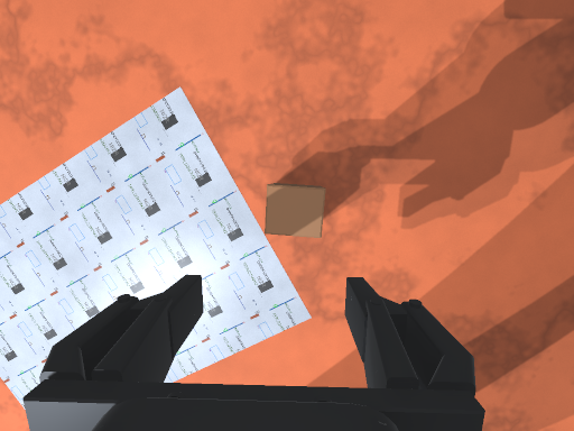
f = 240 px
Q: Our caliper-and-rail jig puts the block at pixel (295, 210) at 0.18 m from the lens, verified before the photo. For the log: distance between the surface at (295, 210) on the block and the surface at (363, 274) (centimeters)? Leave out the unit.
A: 11.5
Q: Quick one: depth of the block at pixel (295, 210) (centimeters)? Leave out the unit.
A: 18
